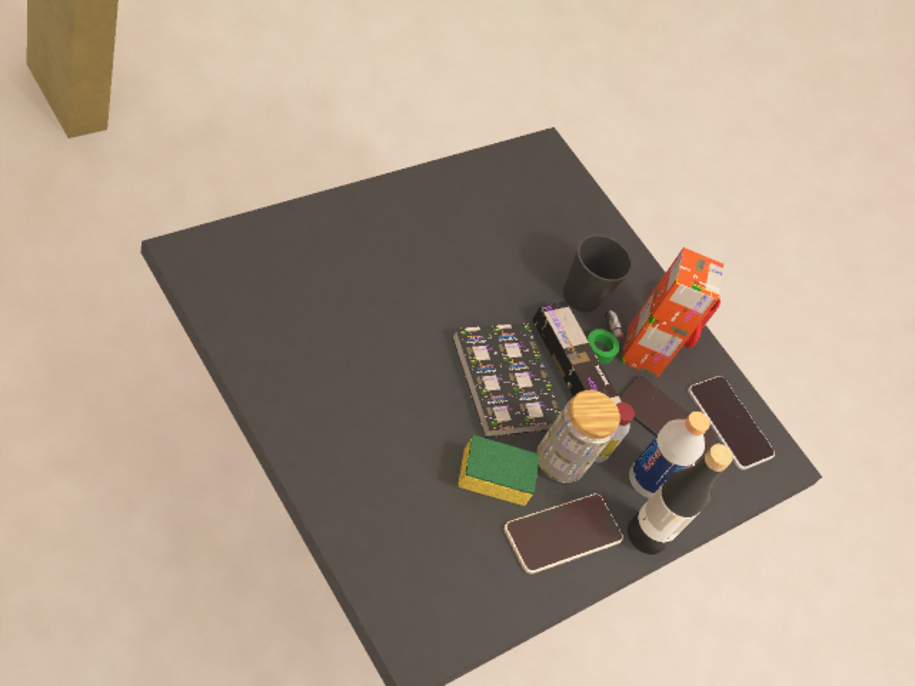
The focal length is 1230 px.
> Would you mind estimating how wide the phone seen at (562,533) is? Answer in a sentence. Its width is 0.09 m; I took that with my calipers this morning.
The span of the phone seen at (562,533) from edge to edge is 0.09 m.
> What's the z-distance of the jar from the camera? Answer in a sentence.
The range from the camera to the jar is 1.96 m.
